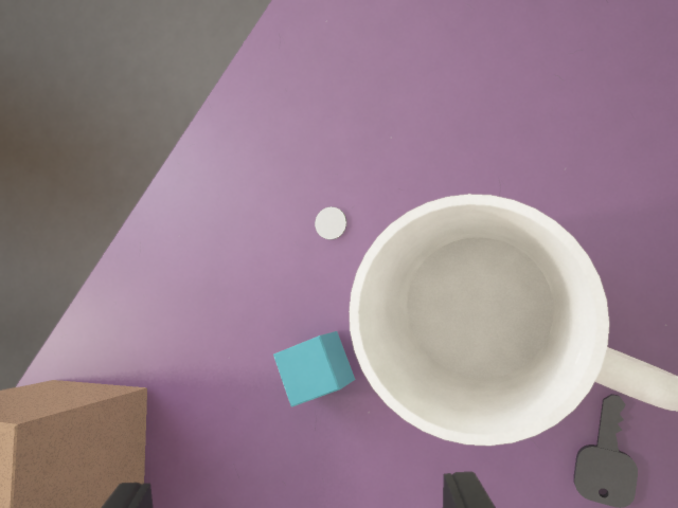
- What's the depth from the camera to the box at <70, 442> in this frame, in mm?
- 230 mm
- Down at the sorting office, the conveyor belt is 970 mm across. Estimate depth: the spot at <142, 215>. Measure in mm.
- 295 mm
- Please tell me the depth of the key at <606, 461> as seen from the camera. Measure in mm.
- 200 mm
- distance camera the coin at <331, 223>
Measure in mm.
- 251 mm
